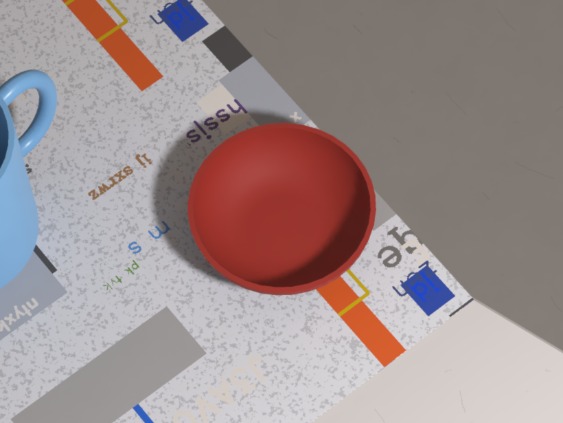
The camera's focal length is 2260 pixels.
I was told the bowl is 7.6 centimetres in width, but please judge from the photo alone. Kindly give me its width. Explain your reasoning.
Distance from the camera ≈ 122.7 cm
Edge pixels: (188, 213), (376, 205)
Apparent size = √((376 − 188)² + (213 − 205)²) = 188 px
Real size = distance from the camera × apparent size / focal length = 122.7 × 188 / 2260 = 10.2 cm
